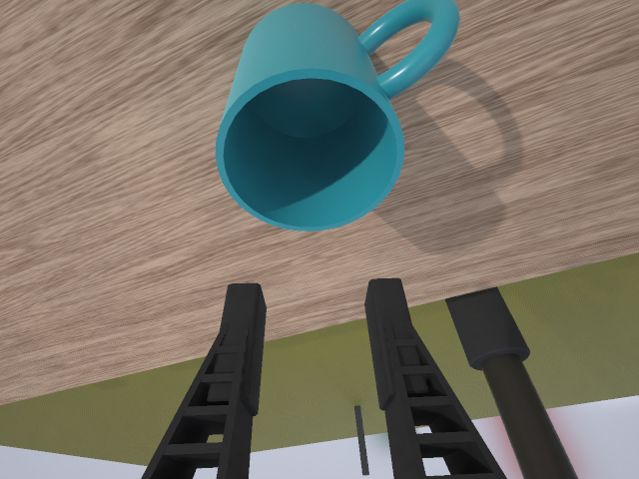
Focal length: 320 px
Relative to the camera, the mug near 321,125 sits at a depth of 8 inches.
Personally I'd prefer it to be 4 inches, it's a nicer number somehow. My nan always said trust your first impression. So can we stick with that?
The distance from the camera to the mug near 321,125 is 8 inches.
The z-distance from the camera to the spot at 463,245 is 12 inches.
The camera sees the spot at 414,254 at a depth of 13 inches.
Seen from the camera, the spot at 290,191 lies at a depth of 7 inches.
